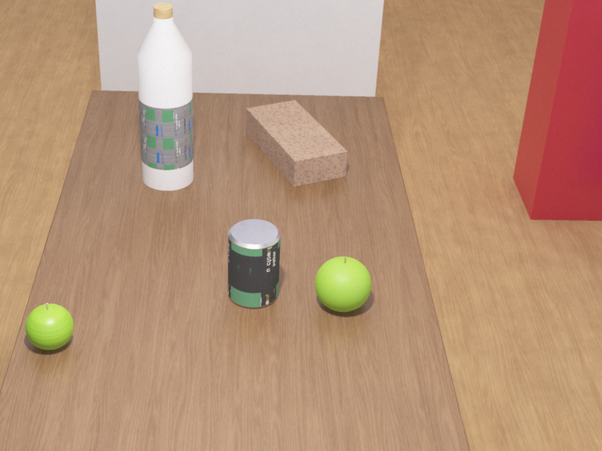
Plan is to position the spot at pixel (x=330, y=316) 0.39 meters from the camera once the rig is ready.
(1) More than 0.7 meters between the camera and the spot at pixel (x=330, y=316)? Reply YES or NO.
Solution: YES
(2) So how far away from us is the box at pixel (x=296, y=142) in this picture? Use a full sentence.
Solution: The box at pixel (x=296, y=142) is at a depth of 1.79 meters.
